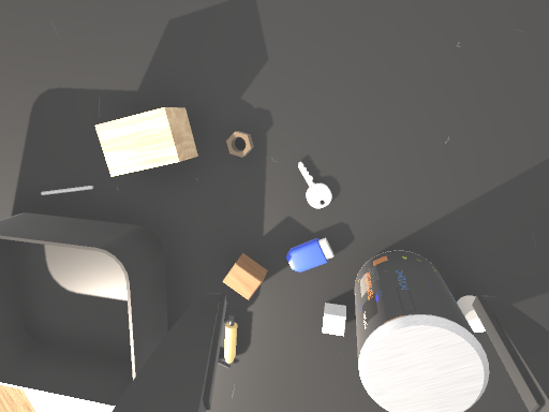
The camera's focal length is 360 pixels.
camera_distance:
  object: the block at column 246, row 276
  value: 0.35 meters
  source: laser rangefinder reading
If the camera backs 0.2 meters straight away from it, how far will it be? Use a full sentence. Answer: That comes to 0.55 meters.
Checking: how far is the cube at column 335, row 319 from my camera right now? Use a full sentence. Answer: In camera coordinates, the cube at column 335, row 319 has a depth of 0.35 meters.
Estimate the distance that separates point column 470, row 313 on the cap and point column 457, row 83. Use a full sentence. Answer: Going straight from point column 470, row 313 on the cap to point column 457, row 83 covers 0.201 meters.
